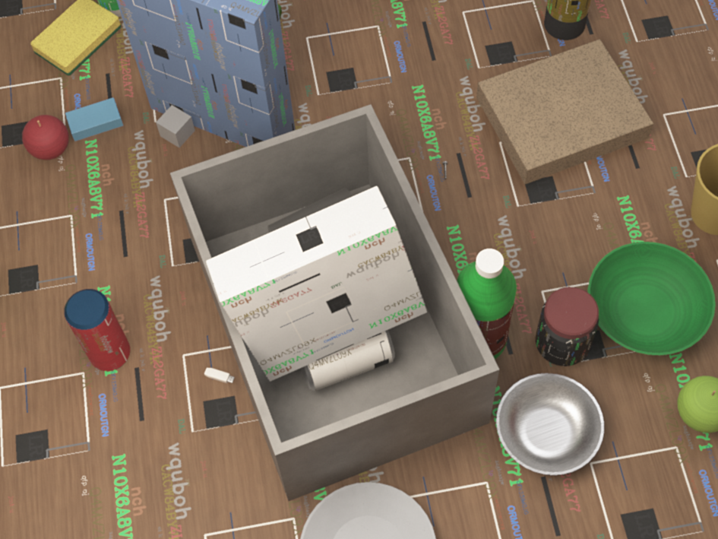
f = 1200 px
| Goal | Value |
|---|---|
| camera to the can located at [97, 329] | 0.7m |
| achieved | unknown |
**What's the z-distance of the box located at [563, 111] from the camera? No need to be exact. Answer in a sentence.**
The range from the camera to the box located at [563, 111] is 1.6m.

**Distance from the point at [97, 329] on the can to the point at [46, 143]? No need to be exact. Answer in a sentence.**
As the crow flies, the point at [97, 329] on the can to the point at [46, 143] is 0.3m.

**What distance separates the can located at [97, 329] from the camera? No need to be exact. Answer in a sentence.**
The range from the camera to the can located at [97, 329] is 1.4m.

